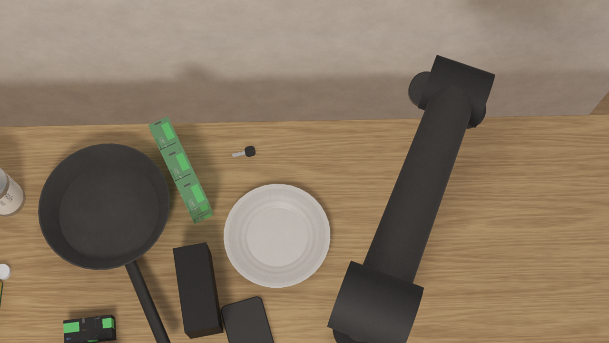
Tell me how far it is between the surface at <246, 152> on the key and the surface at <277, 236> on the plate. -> 0.6 ft
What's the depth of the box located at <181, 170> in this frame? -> 5 ft
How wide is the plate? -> 0.6 ft
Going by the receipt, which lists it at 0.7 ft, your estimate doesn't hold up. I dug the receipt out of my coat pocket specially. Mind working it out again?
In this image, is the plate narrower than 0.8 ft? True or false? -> True
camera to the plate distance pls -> 5.7 ft
